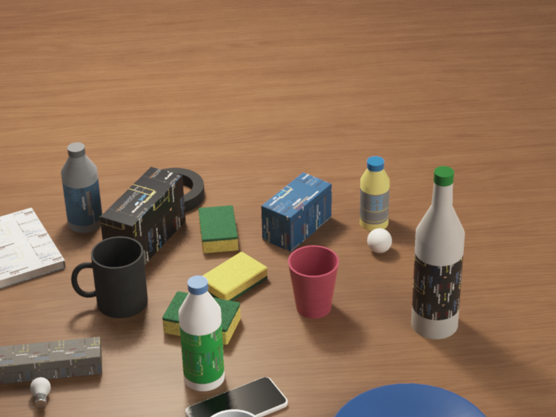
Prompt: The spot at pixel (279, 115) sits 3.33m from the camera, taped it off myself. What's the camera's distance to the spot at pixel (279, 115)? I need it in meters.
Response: 3.33

